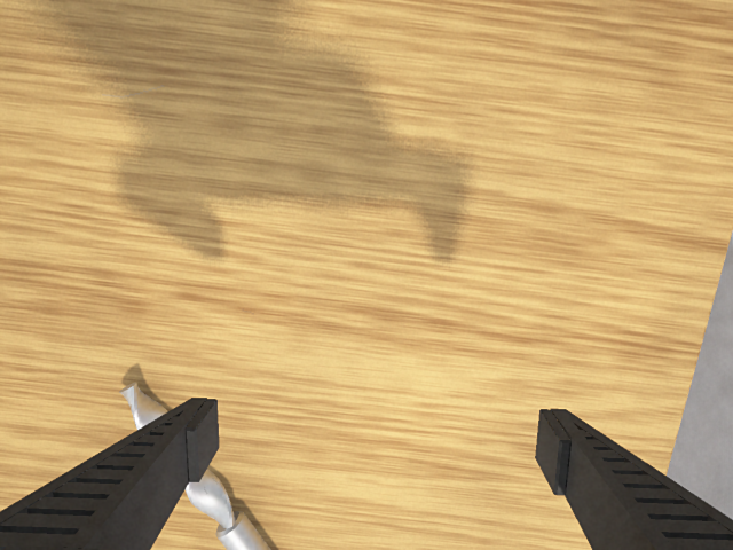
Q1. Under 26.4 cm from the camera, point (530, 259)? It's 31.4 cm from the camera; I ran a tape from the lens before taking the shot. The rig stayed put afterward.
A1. No

